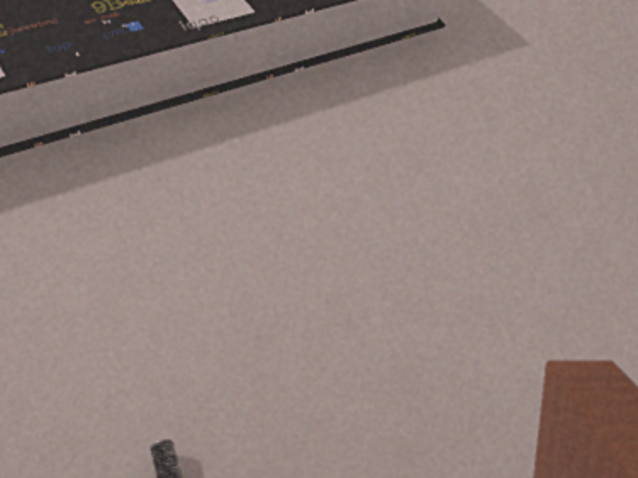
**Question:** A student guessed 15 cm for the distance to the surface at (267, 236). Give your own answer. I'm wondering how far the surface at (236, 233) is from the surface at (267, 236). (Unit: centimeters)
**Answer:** 0.6

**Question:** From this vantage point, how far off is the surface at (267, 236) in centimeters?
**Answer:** 16.8

